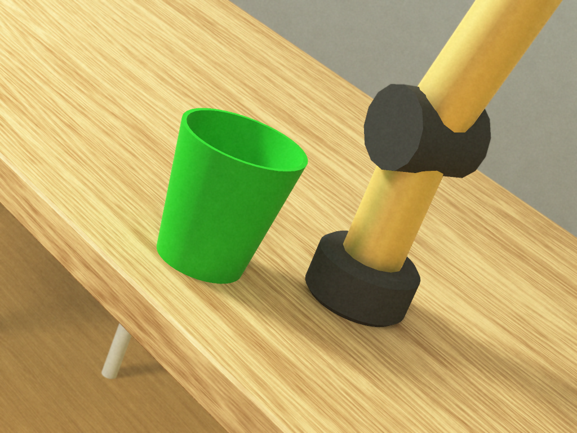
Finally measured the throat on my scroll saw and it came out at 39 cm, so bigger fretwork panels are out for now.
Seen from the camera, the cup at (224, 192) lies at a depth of 76 cm.
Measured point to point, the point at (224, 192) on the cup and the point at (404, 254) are 13 cm apart.
